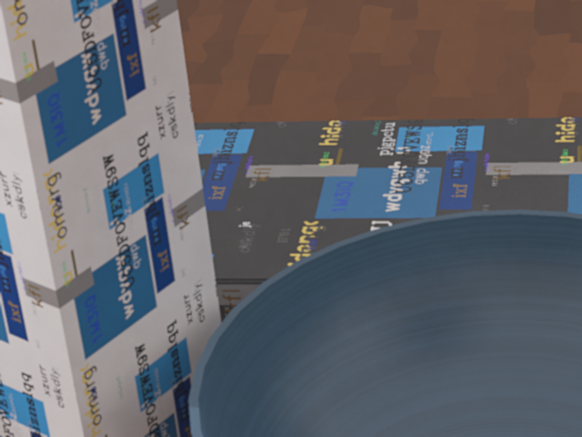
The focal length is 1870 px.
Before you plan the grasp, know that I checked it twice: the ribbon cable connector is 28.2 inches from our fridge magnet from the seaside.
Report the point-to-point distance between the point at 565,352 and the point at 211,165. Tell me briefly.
About 7.8 inches, straight-line.

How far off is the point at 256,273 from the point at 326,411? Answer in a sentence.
They're about 3.4 inches apart.

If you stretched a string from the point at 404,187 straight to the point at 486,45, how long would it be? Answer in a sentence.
It comes to 7.1 inches.

